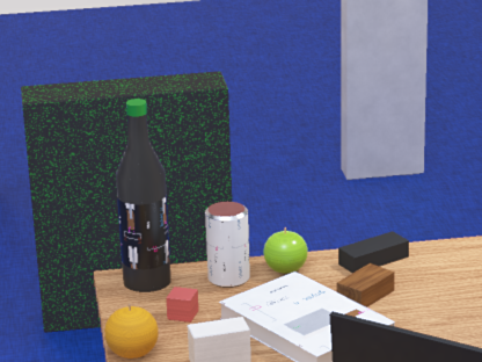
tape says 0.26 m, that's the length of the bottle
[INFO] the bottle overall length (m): 0.26
